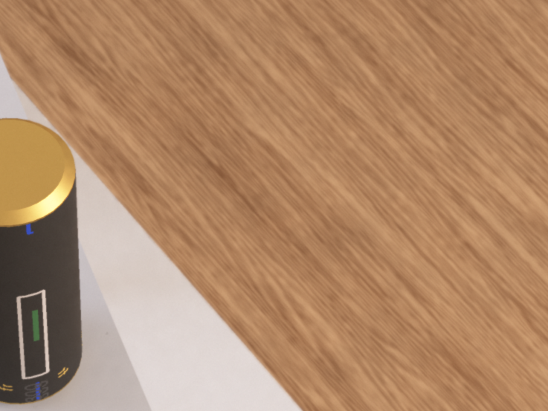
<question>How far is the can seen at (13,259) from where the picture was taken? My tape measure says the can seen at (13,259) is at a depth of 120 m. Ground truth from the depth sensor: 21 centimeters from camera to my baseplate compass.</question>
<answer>About 116.8 centimeters, going by the photo. Is 120 m a typo?</answer>
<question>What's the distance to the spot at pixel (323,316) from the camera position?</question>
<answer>244.8 centimeters</answer>
